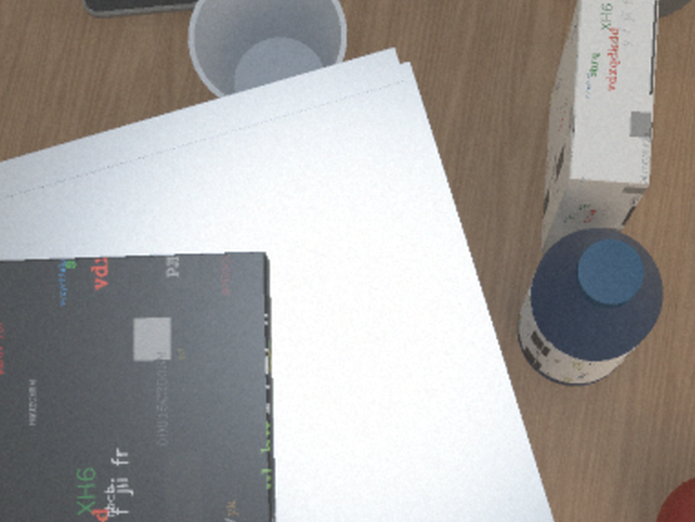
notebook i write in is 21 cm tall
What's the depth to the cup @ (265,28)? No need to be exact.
98 cm
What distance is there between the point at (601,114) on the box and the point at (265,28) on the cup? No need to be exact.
26 cm
